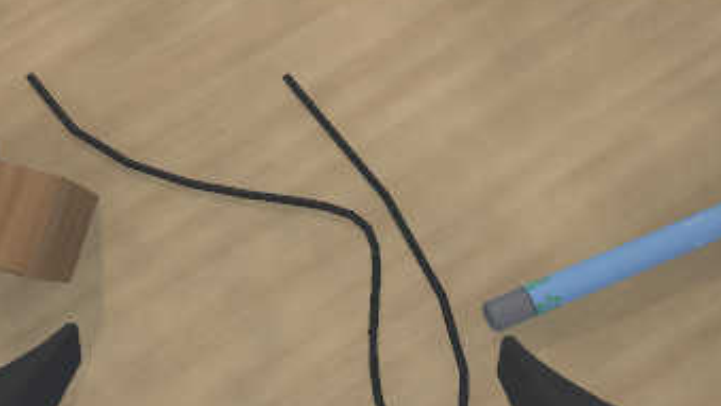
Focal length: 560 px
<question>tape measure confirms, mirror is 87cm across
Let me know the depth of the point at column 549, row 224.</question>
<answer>Roughly 20.9cm</answer>
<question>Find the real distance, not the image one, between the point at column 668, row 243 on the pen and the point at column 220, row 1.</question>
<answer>Roughly 18.3cm</answer>
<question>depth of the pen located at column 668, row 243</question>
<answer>Roughly 19.9cm</answer>
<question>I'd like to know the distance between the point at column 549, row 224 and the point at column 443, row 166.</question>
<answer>Roughly 4.2cm</answer>
